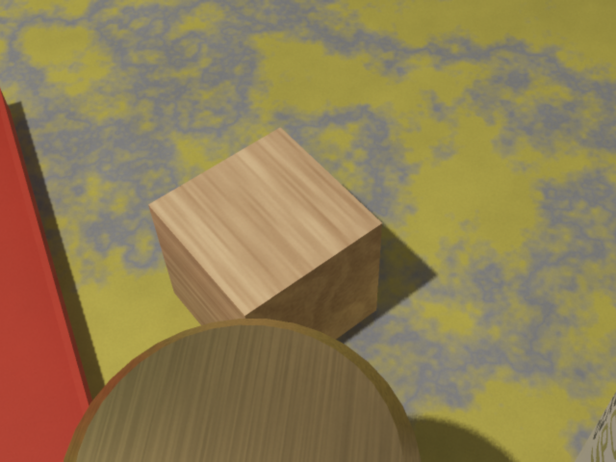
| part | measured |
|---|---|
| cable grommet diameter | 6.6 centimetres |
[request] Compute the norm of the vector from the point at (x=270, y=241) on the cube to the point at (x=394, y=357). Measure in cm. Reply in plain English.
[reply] The point at (x=270, y=241) on the cube and the point at (x=394, y=357) are 7 centimetres apart.
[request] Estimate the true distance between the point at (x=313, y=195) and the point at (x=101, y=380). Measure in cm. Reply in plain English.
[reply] As the crow flies, the point at (x=313, y=195) to the point at (x=101, y=380) is 10.2 centimetres.
